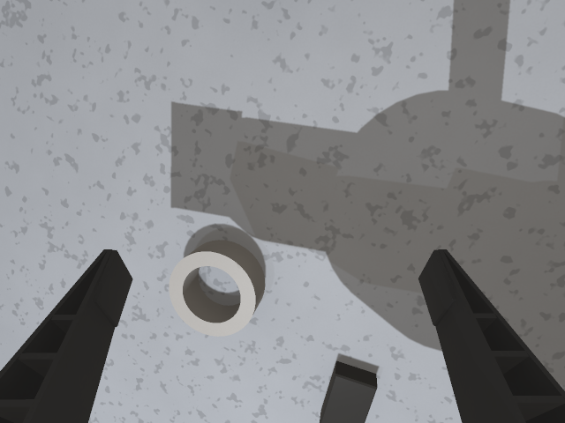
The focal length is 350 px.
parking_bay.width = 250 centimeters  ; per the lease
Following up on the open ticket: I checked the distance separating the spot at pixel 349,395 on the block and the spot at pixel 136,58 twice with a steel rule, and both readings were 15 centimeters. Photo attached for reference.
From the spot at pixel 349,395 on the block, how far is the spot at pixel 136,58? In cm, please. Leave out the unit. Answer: 15
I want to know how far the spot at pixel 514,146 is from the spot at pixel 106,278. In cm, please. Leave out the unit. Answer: 12.3
